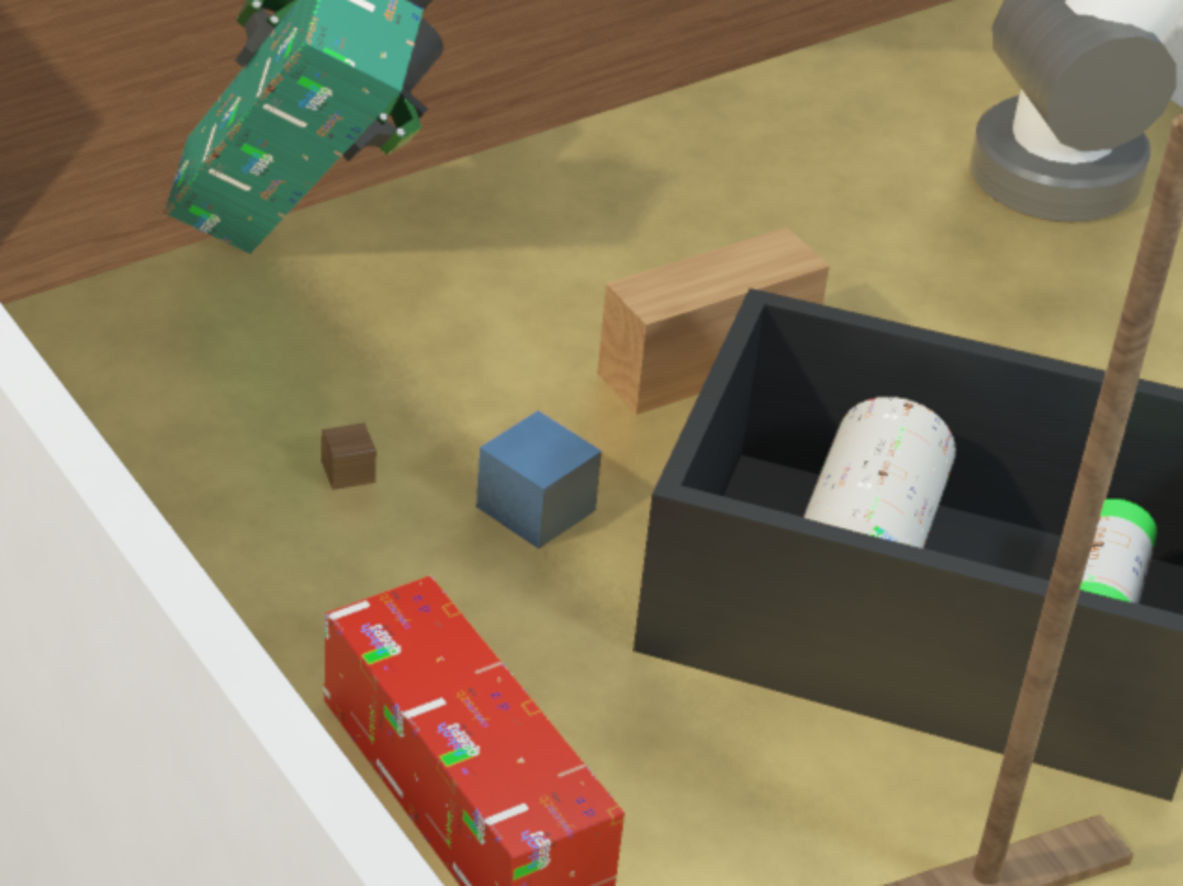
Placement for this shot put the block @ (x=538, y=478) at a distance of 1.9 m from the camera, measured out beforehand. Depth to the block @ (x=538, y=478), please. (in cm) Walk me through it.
Depth ≈ 190.0 cm (from the question)
Answer: 190.0 cm
